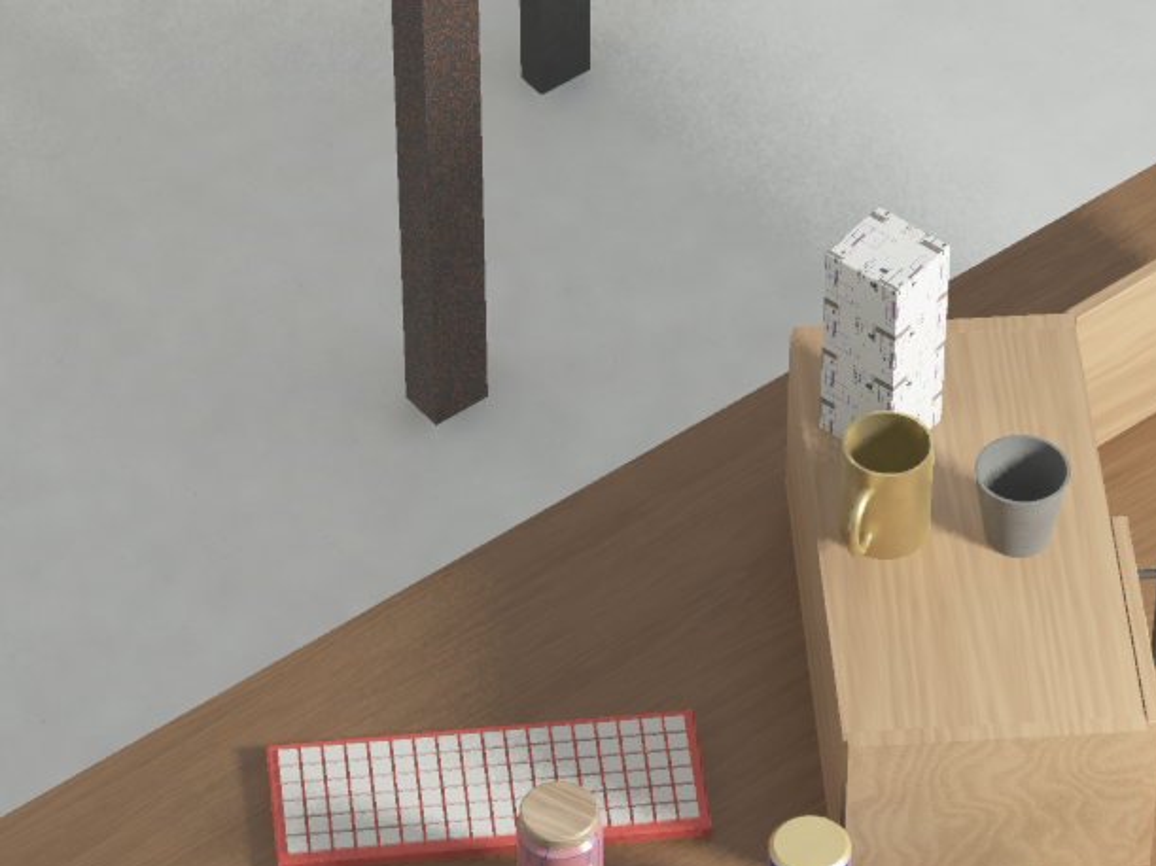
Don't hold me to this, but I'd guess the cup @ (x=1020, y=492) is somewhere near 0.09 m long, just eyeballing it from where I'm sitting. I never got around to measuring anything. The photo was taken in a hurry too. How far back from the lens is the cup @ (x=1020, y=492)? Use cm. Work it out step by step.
Physical size ~ 9.9 cm
Opposite edges: (1022, 435), (1022, 556)
Apparent size = 556 - 435 = 121 px
Focal length ~ 6060 px
Depth = focal length * physical size / apparent size = 6060 * 9.9 / 121 = 495.8 cm
